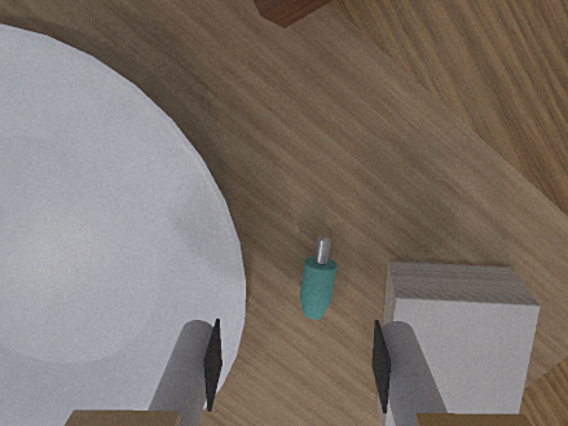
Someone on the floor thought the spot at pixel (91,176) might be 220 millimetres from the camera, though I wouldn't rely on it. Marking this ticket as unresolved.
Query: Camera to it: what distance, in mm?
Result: 185 mm
